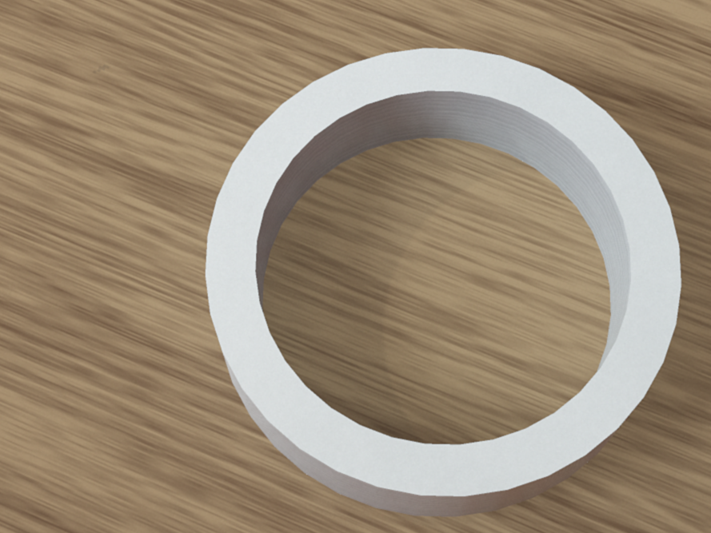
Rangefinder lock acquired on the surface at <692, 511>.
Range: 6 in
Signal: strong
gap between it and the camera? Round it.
6 in
